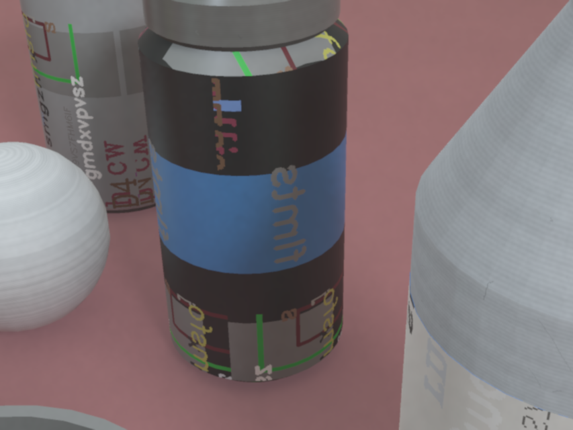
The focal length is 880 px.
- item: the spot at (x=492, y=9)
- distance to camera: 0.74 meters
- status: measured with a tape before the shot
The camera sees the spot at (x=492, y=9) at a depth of 0.74 meters.
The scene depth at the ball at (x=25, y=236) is 0.34 meters.
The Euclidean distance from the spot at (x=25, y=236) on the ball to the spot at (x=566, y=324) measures 0.24 meters.
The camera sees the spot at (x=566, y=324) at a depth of 0.15 meters.
